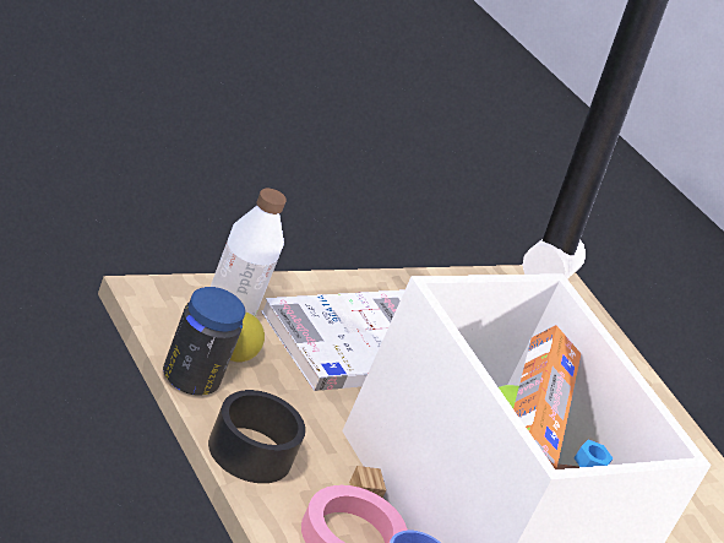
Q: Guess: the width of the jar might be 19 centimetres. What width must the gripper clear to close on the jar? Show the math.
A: Distance from the camera ≈ 204.2 cm
Endpoints: (177, 330), (232, 351)
Size in pixels = √((232 - 177)² + (351 - 330)²) = 59 px
Focal length ≈ 1920 px
Physical size = distance from the camera · size in pixels / focal length = 204.2 · 59 / 1920 = 6.3 cm
